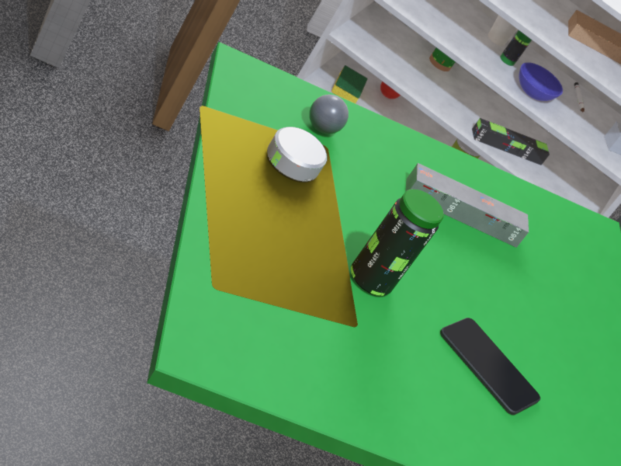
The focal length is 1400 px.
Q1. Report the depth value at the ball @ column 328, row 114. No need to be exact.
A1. approximately 2.1 metres

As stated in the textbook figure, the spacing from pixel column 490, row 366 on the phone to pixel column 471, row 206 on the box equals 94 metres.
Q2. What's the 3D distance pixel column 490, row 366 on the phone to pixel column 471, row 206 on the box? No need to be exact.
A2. It looks closer to 0.3 metres, so I'd double-check that 94 metres.

